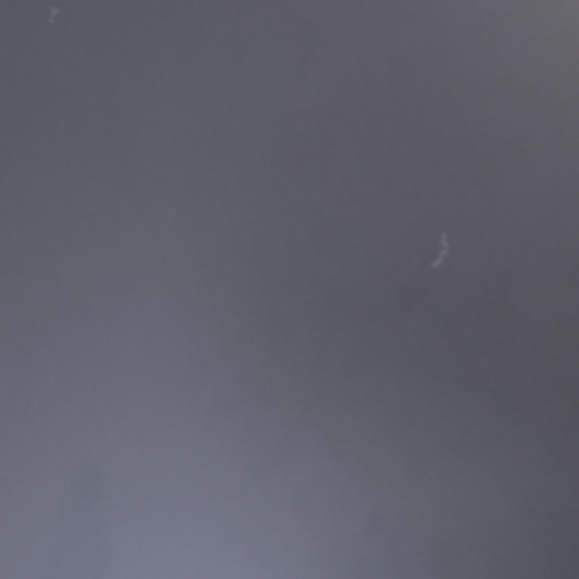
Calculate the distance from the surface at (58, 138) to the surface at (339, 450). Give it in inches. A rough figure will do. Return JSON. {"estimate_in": 2}
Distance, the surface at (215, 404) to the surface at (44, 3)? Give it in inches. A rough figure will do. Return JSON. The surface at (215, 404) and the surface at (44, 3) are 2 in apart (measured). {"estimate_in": 2}
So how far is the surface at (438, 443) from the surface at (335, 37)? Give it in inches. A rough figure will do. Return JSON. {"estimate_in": 2}
